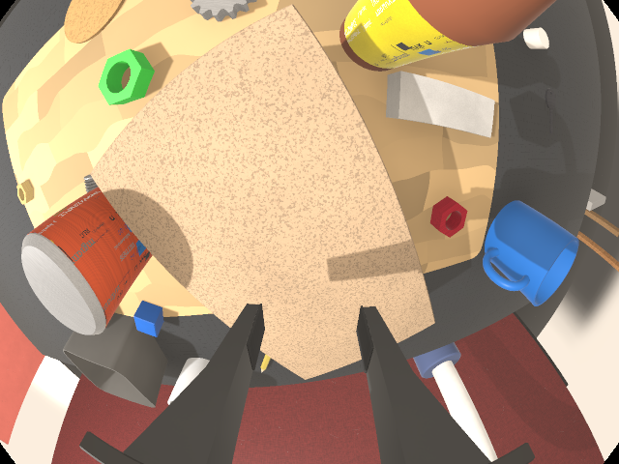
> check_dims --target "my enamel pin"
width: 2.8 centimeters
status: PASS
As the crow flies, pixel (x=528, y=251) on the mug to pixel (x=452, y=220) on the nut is 9.6 centimeters.
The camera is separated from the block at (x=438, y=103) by 13.4 centimeters.
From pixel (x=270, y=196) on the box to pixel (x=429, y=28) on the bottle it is 9.7 centimeters.
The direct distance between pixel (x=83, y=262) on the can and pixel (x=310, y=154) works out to 11.1 centimeters.
